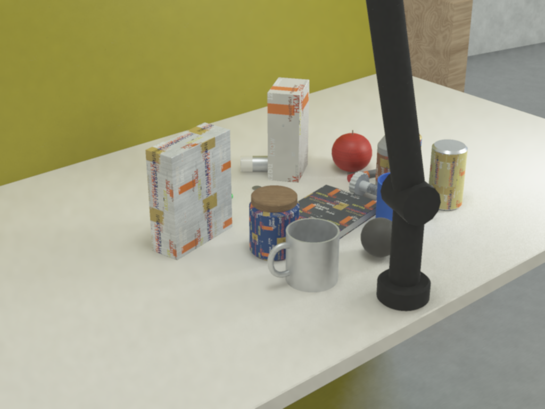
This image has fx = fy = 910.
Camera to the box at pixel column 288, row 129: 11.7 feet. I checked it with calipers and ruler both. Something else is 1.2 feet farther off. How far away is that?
12.9 feet

